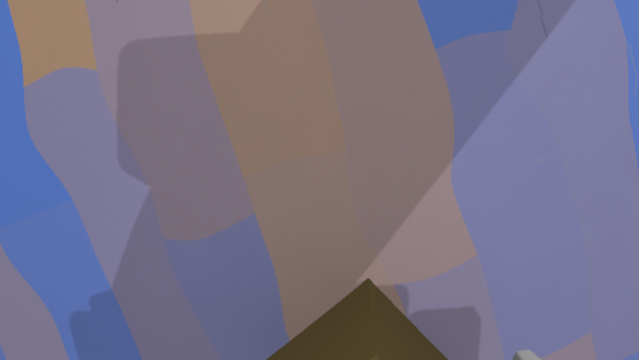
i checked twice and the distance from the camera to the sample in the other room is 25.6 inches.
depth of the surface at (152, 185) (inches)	5.5
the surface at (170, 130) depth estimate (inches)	5.3
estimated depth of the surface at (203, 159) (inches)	5.4
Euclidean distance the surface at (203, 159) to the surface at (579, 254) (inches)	4.5
